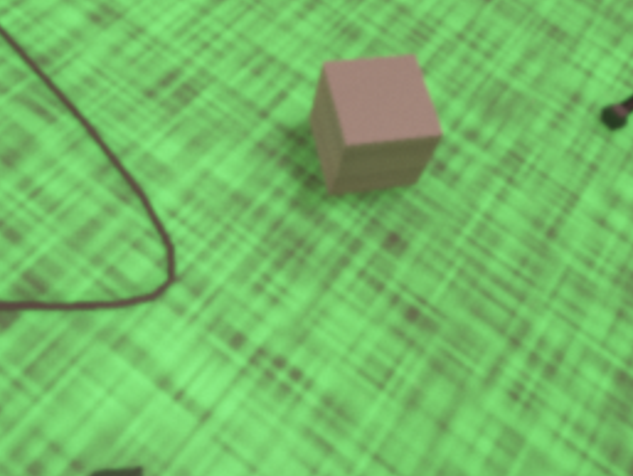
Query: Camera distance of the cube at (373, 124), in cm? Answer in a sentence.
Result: Measured from the camera, the cube at (373, 124) is 29.4 centimetres away.
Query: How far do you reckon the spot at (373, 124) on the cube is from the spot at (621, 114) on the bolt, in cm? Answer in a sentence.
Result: From the spot at (373, 124) on the cube to the spot at (621, 114) on the bolt it is 14.2 centimetres.
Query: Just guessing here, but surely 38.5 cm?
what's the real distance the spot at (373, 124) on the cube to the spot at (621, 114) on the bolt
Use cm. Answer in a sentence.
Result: Going straight from the spot at (373, 124) on the cube to the spot at (621, 114) on the bolt covers 14.2 centimetres.
